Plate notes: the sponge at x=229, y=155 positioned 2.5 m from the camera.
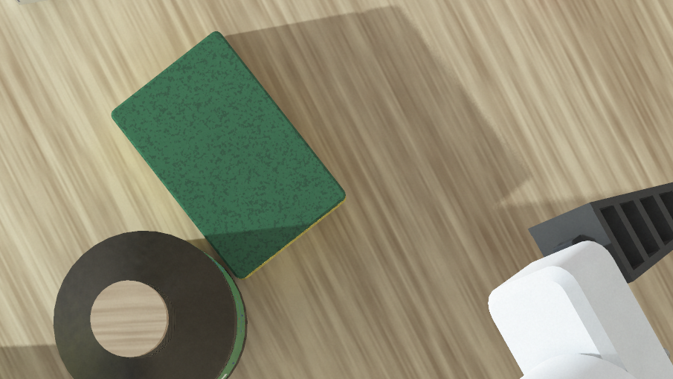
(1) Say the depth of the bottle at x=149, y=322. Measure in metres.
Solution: around 2.16 m
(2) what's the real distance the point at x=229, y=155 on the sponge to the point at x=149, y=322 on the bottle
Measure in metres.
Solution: around 0.35 m
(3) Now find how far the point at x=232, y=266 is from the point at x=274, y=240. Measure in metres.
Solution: around 0.03 m
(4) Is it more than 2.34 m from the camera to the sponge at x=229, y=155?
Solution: yes
